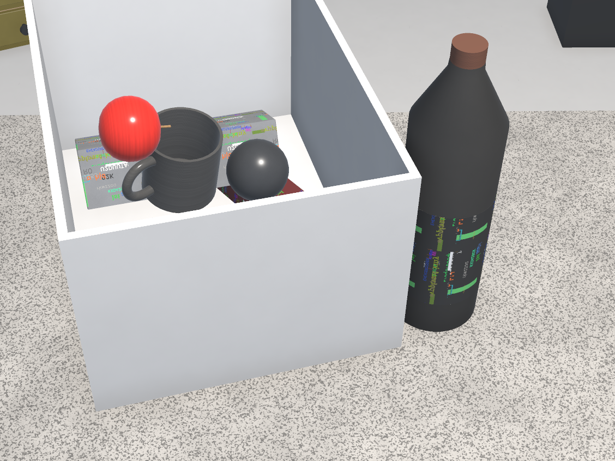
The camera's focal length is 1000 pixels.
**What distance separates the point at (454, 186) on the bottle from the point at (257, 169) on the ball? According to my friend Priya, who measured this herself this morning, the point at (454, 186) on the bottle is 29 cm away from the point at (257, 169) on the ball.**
29 cm

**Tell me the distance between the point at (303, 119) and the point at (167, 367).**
47.9 cm

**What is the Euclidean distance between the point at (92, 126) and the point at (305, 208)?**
54.6 cm

